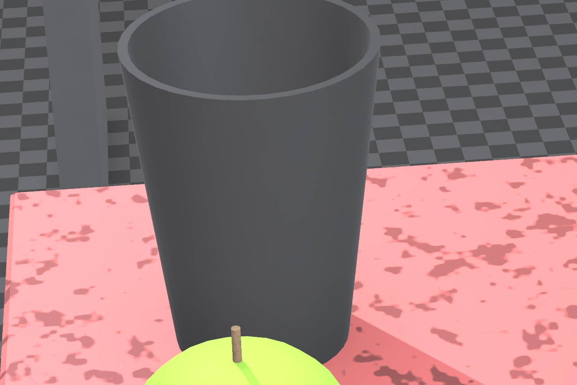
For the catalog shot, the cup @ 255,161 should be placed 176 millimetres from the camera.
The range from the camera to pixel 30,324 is 749 millimetres.
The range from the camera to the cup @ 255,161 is 669 millimetres.
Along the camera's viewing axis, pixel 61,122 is 2427 millimetres out.
